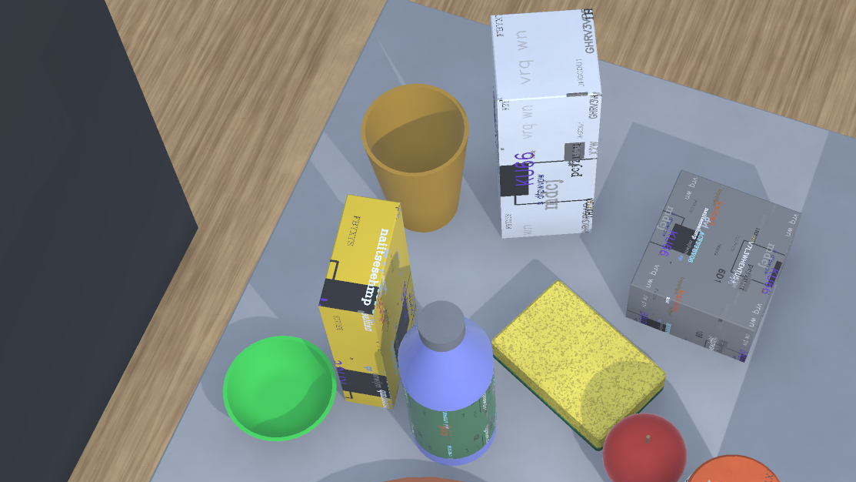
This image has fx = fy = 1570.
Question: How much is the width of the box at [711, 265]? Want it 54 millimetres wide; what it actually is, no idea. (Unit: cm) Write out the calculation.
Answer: Distance ~ 114.3 cm
Endpoints: (650, 240), (773, 288)
Size in pixels = sqrt((773 - 650)**2 + (288 - 240)**2) = 132 px
Physical size = distance * size in pixels / focal length = 114.3 * 132 / 1570 = 9.6 cm
